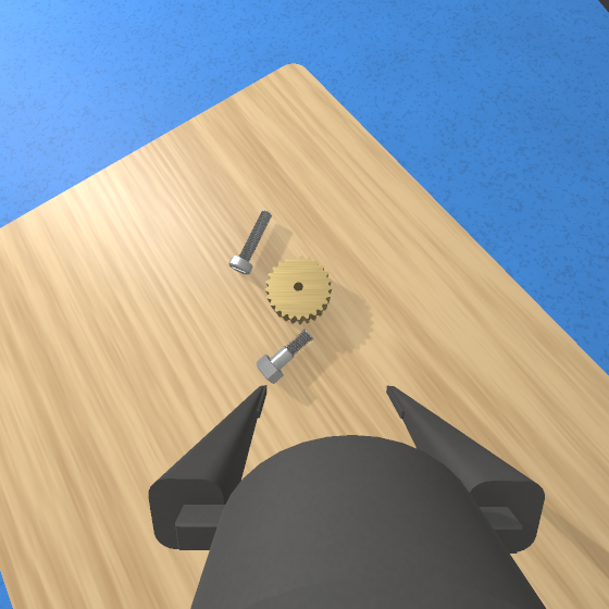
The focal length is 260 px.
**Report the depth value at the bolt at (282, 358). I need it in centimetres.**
19.3

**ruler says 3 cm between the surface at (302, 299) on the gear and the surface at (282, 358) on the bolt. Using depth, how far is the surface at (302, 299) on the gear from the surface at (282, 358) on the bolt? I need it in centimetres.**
3

